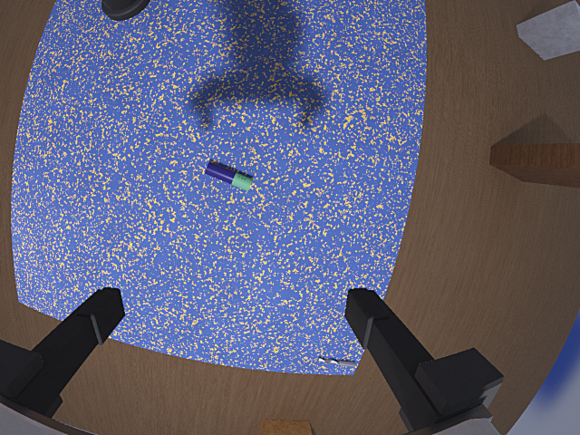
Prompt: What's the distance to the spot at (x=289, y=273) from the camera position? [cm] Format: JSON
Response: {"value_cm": 40.8}

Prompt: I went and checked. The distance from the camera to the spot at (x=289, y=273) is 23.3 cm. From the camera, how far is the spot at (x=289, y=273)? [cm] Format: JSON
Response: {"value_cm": 23.3}

